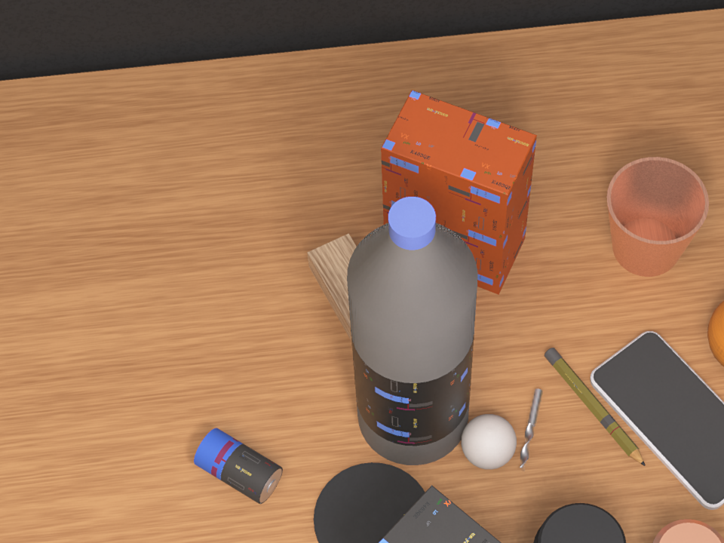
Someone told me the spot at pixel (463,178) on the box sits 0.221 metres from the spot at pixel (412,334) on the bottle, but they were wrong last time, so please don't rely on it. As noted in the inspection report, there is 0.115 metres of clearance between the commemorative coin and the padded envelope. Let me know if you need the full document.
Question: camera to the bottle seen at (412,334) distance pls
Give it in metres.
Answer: 1.117 metres

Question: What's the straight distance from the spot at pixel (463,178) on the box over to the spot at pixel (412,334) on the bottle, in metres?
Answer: 0.183 metres

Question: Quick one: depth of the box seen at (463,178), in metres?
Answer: 1.257 metres

